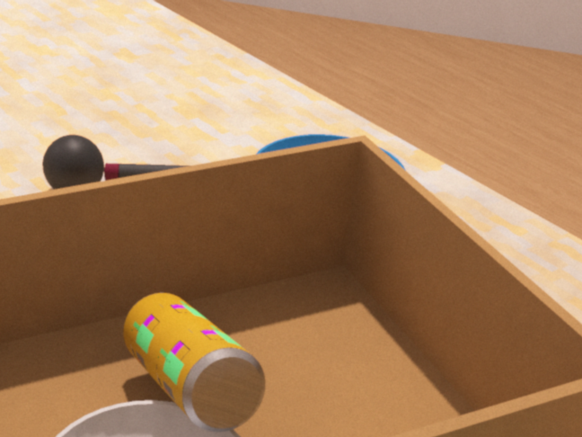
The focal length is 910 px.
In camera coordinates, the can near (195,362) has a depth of 53.1 cm.
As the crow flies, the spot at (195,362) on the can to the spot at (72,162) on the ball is 35.4 cm.
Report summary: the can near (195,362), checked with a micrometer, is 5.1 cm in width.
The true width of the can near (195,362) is 5.1 cm.
